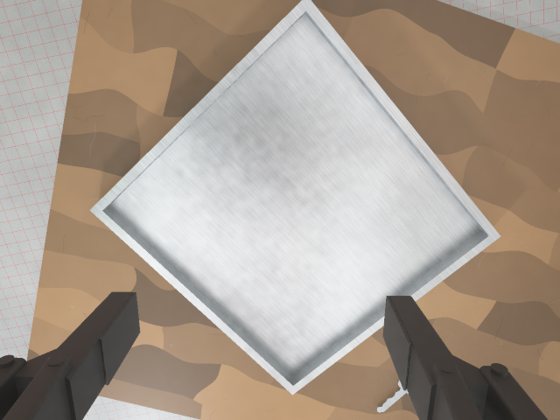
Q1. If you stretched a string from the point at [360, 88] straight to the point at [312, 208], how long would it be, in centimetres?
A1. 9.3 cm

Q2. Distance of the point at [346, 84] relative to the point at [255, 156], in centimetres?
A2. 8.2 cm

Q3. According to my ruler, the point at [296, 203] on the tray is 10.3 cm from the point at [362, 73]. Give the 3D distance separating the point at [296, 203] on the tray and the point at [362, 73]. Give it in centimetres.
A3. 10.3 cm

